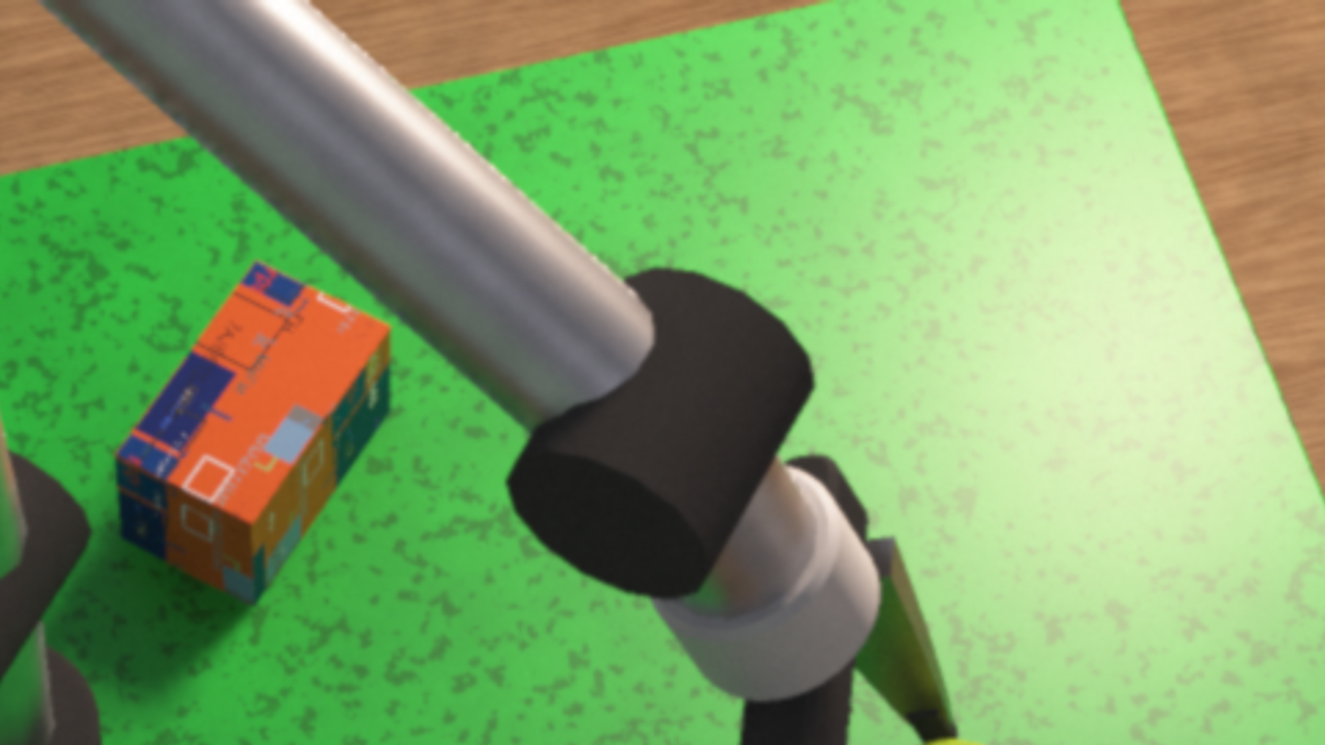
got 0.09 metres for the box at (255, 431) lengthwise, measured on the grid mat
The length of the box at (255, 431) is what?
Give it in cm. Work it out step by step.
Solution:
Real size: about 9.0 cm, as given
Answer: 9.0 cm
